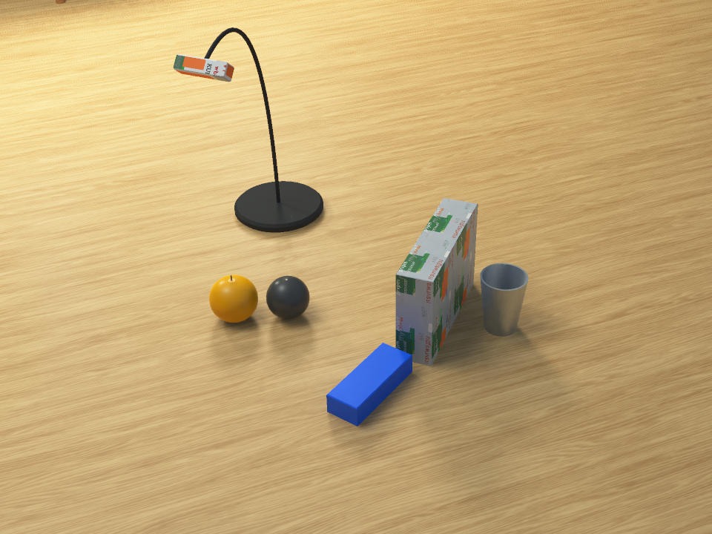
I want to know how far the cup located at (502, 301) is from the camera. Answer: 4.9 feet.
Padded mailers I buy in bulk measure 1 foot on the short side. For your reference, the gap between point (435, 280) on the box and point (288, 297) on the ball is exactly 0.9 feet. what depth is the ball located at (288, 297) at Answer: 5.3 feet.
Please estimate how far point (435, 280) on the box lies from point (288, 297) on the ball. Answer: 0.9 feet.
